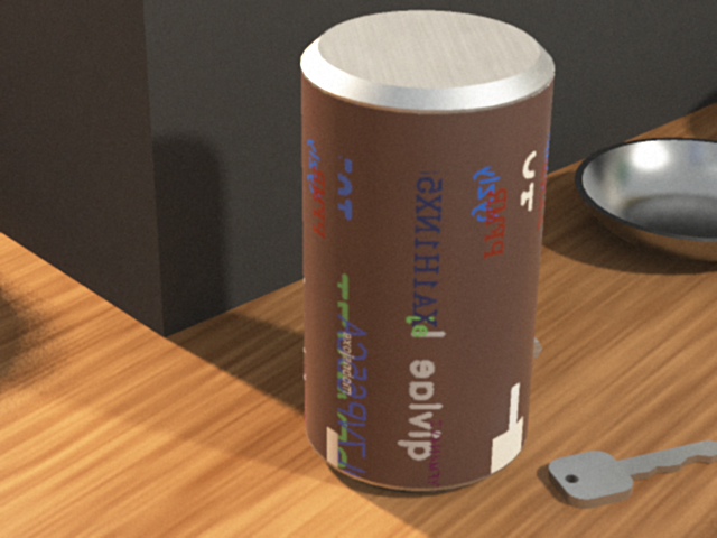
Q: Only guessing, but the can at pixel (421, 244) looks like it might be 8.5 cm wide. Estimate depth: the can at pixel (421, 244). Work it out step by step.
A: True size: about 6.4 cm
Opposite edges: (304, 252), (540, 252)
Size in the image = 540 - 304 = 236 px
Focal length: about 1510 px
Distance = focal length * true size / size in the image = 1510 * 6.4 / 236 = 40.9 cm
